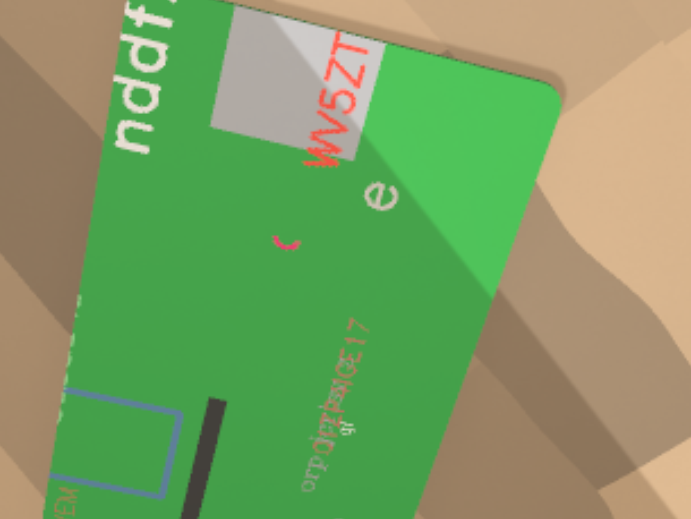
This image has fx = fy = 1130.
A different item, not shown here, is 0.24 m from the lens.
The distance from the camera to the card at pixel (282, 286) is 0.15 m.
